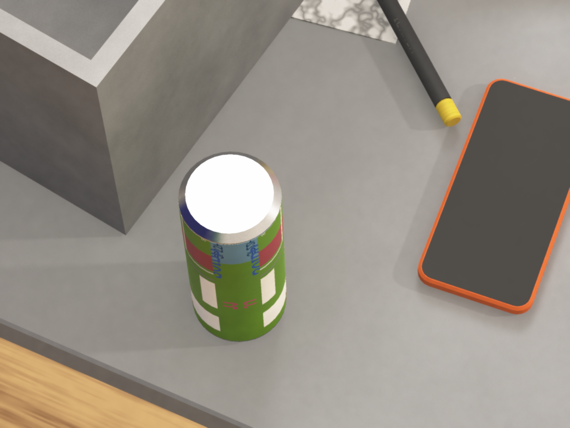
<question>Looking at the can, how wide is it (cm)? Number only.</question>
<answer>5</answer>
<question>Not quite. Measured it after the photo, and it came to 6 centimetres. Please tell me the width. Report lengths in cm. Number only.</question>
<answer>6</answer>
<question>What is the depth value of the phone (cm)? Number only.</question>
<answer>141</answer>
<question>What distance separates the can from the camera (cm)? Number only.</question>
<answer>124</answer>
